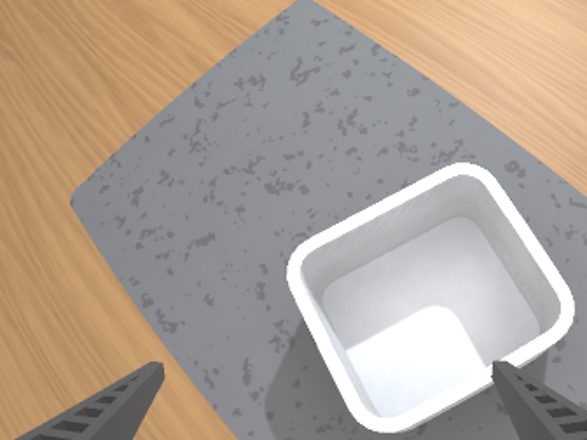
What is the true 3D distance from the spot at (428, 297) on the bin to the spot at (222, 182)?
That's roughly 15.4 centimeters.
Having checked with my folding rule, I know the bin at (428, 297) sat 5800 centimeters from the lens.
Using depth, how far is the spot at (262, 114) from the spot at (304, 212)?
8.3 centimeters or so.
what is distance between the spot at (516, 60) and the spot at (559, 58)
About 3.2 centimeters, straight-line.
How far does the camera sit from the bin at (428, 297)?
5800 centimeters can't be right. It looks like about 29.1 centimeters.
